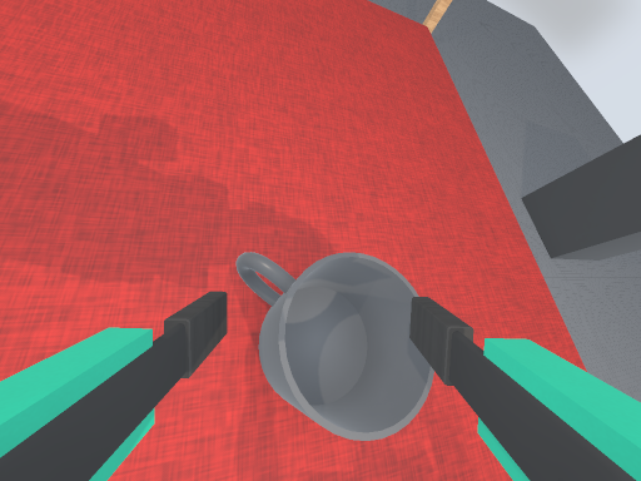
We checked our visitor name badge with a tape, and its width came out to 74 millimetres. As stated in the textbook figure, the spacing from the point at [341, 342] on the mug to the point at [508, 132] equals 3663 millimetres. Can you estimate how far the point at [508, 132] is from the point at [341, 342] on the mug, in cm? 366.3 centimetres
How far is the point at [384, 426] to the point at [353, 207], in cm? 26.7 centimetres
